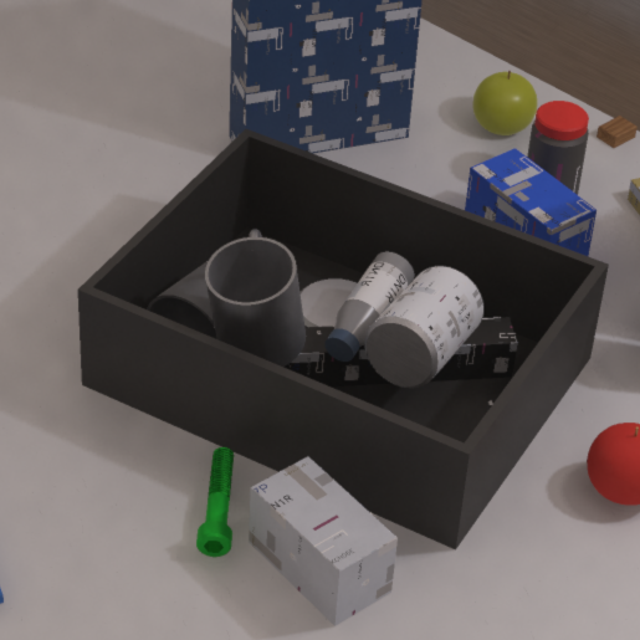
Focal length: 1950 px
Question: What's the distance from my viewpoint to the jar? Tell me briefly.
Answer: About 204 cm.

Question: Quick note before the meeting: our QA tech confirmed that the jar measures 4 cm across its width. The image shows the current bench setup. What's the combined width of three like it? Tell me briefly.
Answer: That would be 12 cm.

